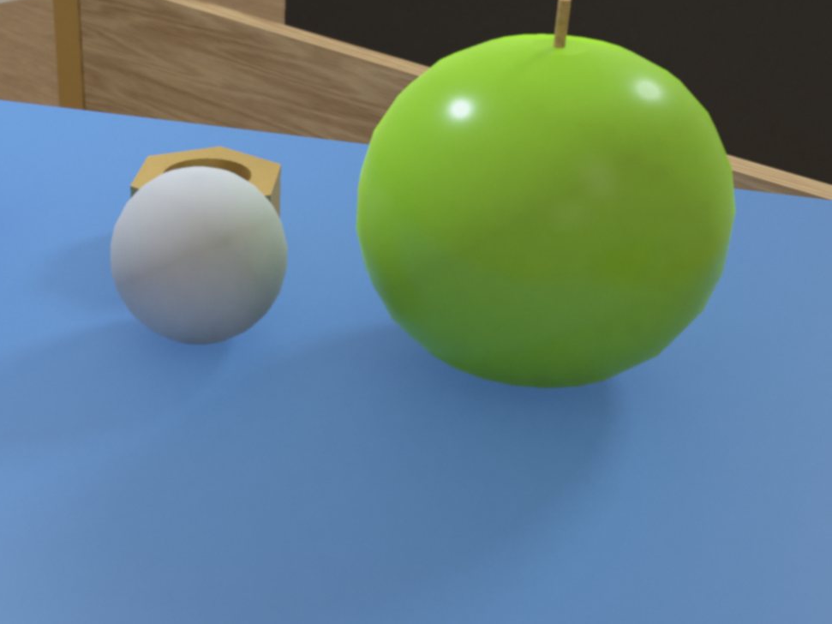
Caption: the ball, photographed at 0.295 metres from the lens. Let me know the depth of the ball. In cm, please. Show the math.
Depth = 29.5 cm, as given
No estimate is needed, so the answer is 29.5 cm.
